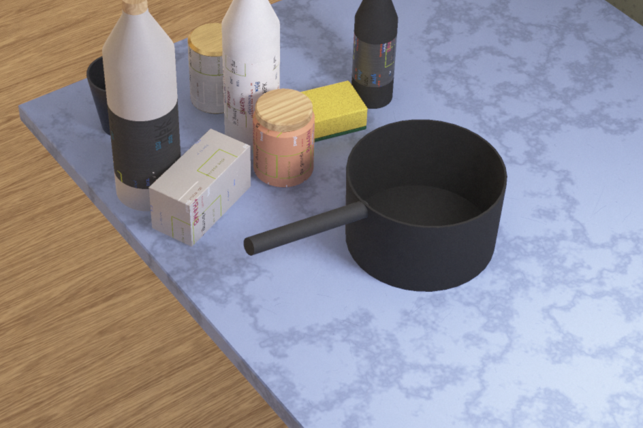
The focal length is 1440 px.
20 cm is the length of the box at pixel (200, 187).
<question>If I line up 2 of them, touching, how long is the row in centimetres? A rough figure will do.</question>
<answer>40</answer>
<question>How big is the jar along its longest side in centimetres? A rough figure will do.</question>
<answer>17</answer>
